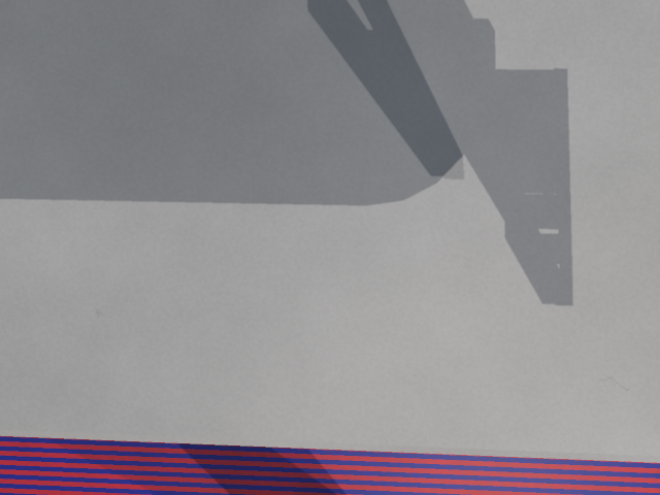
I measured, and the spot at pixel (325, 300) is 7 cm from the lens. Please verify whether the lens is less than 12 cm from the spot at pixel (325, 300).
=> yes
